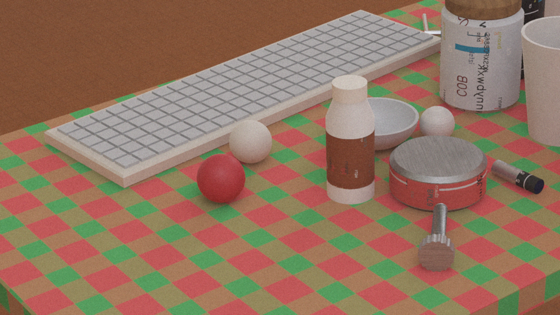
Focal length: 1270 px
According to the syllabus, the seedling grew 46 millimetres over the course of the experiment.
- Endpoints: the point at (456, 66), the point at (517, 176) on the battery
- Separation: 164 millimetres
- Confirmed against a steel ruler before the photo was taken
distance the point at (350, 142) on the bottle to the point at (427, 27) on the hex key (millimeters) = 401
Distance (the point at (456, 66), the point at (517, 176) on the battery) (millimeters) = 164
